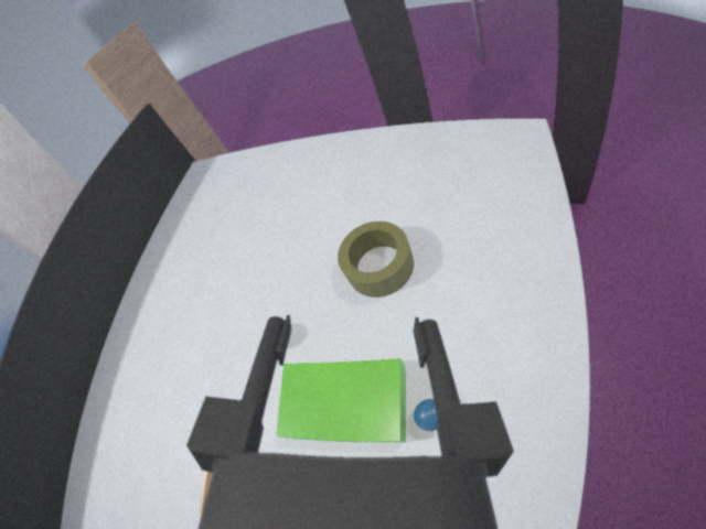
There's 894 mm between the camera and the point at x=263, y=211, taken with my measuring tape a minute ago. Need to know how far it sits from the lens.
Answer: 894 mm
